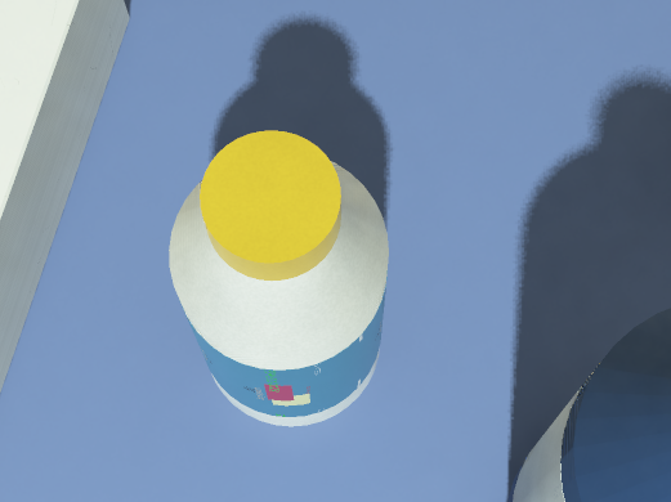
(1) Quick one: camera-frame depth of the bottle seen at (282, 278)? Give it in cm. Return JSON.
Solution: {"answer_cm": 29.6}
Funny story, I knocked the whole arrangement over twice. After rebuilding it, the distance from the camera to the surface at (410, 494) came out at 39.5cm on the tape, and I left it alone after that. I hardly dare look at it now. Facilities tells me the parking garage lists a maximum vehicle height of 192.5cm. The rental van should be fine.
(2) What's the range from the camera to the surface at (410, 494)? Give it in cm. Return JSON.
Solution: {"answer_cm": 39.5}
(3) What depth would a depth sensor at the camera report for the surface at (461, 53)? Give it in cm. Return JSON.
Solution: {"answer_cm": 43.8}
